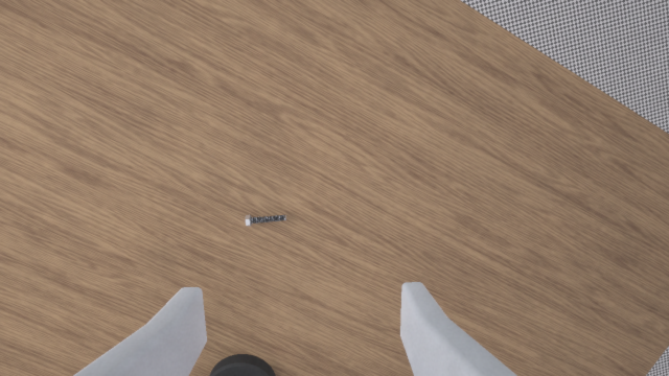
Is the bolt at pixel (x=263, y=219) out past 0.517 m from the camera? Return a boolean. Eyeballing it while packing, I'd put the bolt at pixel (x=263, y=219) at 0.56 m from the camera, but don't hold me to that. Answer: False.
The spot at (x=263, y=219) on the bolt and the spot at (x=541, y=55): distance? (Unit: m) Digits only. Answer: 0.372
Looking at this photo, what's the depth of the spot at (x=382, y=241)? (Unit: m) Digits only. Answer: 0.438
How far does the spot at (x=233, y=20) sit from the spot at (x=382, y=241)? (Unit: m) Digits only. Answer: 0.305
